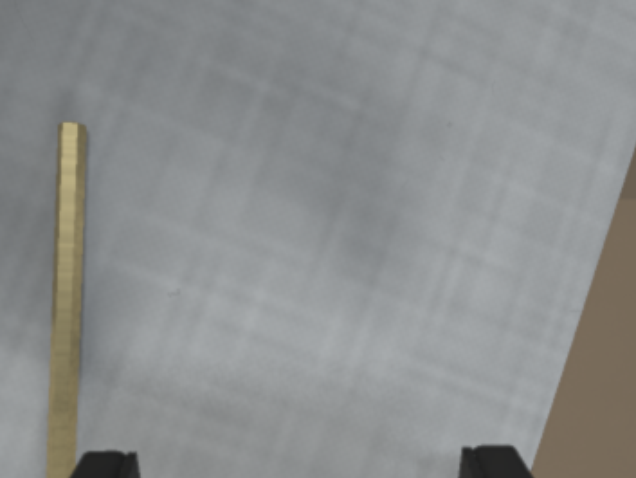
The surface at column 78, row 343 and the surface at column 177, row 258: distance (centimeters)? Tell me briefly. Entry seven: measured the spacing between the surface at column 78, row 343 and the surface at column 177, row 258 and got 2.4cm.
You said it's 2.4cm.
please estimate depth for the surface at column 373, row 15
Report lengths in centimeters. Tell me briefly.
Depth: 13cm.
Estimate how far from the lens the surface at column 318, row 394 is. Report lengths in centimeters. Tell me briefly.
That's 12.4cm.
